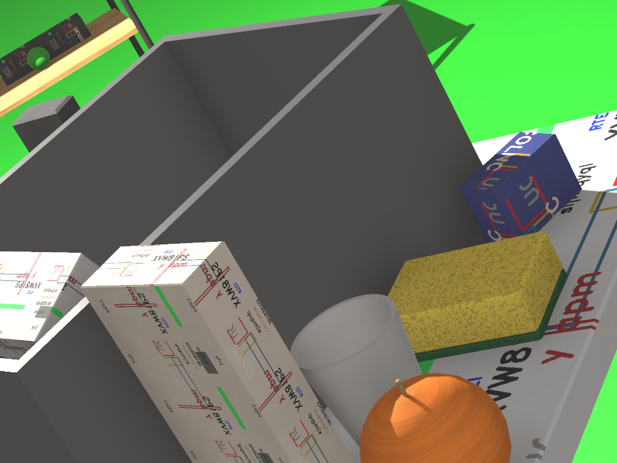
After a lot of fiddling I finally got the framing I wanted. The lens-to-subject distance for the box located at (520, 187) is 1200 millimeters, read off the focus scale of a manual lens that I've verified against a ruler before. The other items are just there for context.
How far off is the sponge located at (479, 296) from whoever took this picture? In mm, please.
1100 millimeters.

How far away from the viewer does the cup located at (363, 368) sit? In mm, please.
That's 1006 millimeters.

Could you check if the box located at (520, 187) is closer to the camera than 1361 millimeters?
yes

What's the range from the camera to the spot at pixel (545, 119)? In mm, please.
3203 millimeters.

